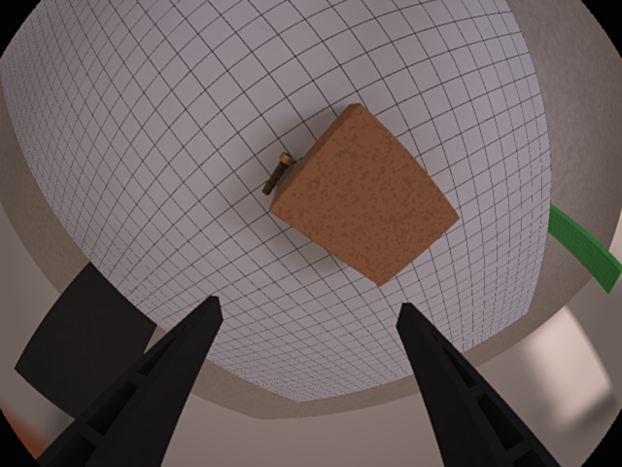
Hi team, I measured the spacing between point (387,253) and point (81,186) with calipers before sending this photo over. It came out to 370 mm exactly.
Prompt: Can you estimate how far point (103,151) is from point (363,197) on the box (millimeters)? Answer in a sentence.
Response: It comes to 271 mm.

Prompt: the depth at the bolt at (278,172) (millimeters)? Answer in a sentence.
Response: That's 169 mm.

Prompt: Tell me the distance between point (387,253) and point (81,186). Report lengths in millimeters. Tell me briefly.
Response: Based on your figure, 370 mm.

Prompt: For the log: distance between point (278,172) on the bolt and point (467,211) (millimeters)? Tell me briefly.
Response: Straight line: 195 mm.

